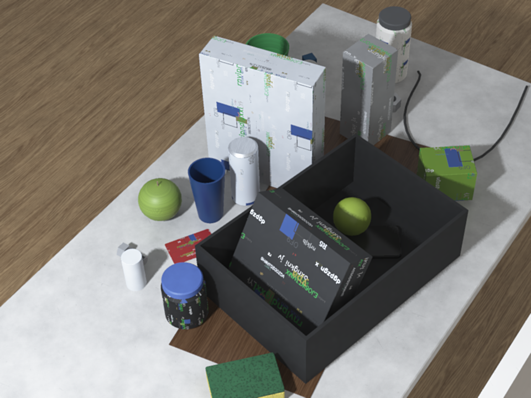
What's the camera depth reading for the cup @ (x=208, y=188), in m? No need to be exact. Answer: Approximately 1.7m.
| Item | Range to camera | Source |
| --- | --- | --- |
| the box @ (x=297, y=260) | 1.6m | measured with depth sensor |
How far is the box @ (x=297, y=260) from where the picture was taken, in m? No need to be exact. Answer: 1.6m.
